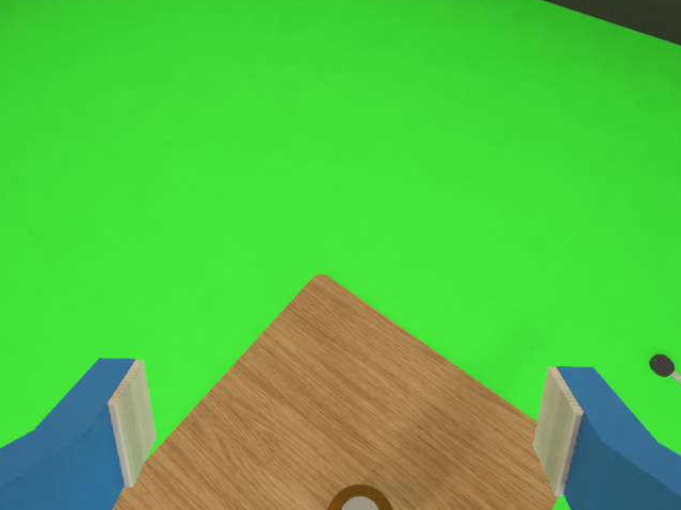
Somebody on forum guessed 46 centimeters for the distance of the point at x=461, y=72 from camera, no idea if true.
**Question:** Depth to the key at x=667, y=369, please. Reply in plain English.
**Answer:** The key at x=667, y=369 sits 59.6 centimeters from the camera.

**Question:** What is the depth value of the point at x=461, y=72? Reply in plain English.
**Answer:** Measured from the camera, the point at x=461, y=72 is 86 centimeters away.

